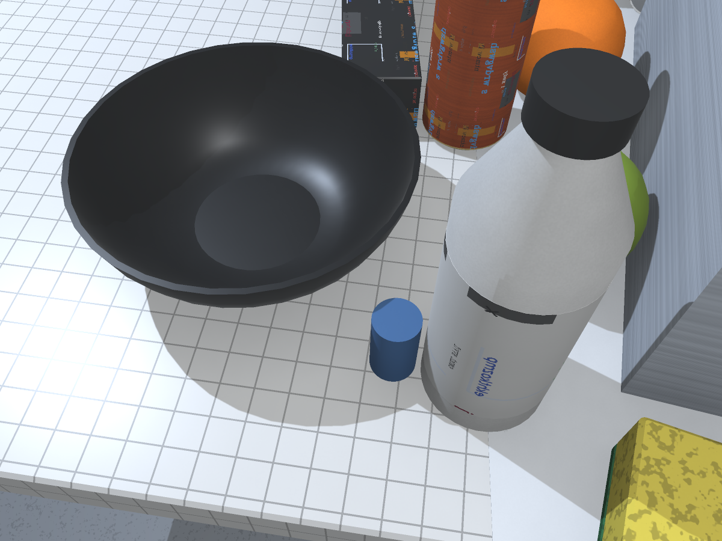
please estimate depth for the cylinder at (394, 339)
26.6 centimeters.
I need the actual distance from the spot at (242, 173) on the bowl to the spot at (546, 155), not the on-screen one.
23 centimeters.
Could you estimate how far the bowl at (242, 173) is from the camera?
36.7 centimeters.
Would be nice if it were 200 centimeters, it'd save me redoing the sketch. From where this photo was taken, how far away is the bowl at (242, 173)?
36.7 centimeters.
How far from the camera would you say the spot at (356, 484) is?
26.8 centimeters.
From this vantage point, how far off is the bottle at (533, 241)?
18.3 centimeters.
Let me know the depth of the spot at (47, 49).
44.1 centimeters.
